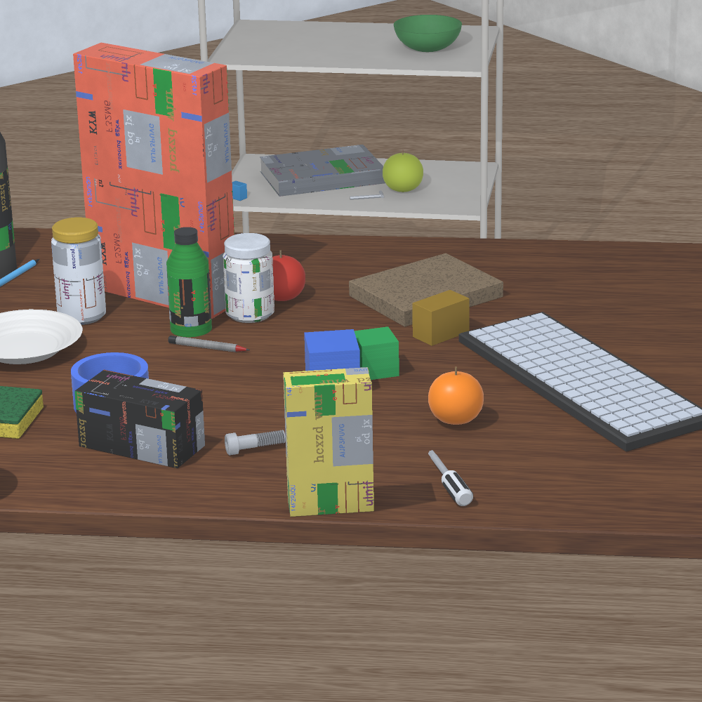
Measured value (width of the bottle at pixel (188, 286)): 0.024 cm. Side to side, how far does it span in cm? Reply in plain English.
That 0.024 cm doesn't fit this picture. I'd estimate 5 cm.
